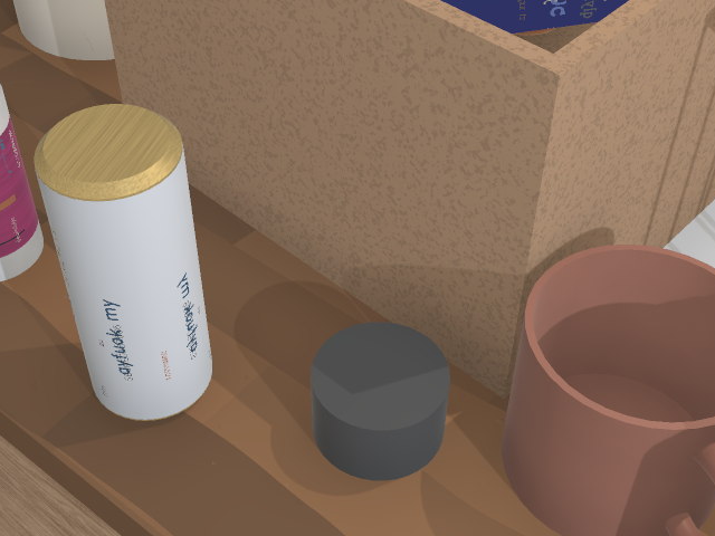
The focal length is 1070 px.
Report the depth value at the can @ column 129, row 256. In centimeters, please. 38.4
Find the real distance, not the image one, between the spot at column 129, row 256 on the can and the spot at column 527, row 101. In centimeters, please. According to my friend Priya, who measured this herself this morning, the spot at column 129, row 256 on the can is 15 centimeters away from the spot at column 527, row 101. 15
